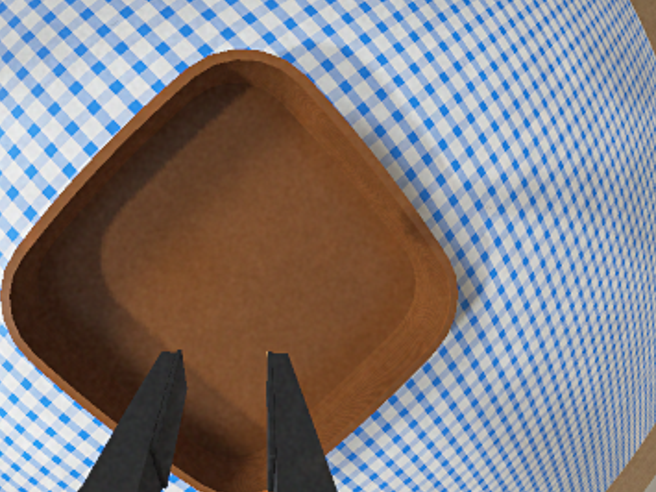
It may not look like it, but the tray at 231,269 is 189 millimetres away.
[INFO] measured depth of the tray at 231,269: 189 millimetres
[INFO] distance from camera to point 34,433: 161 millimetres
